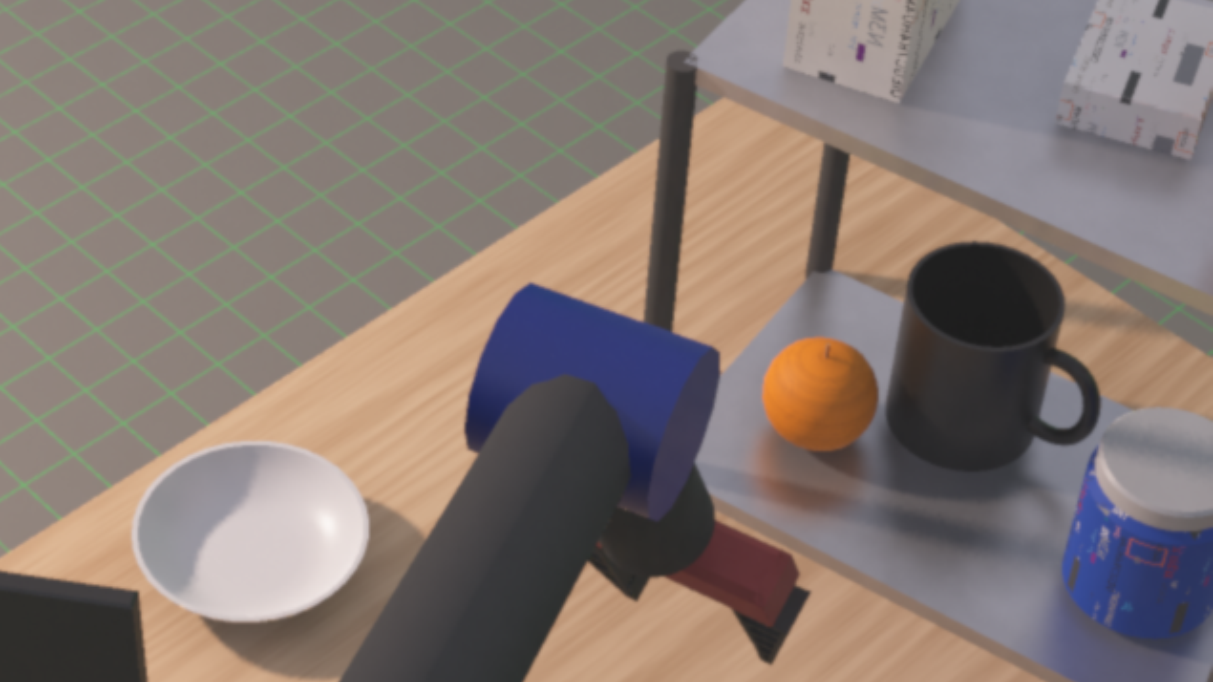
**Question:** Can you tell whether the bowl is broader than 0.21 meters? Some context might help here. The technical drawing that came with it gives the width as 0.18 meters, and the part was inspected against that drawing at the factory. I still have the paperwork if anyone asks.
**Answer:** No.

